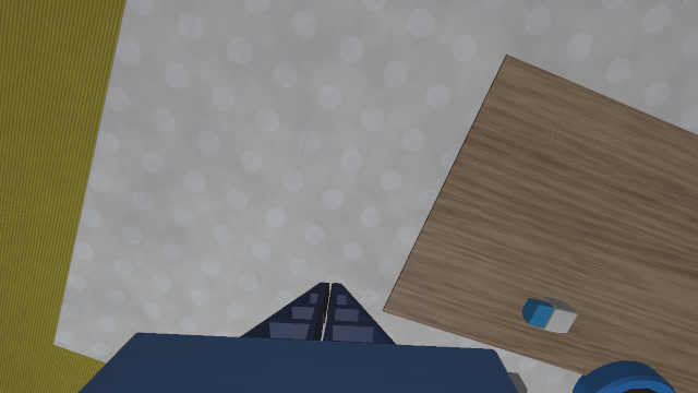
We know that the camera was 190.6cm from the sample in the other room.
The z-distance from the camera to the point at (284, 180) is 24.9cm.
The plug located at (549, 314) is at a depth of 26.5cm.
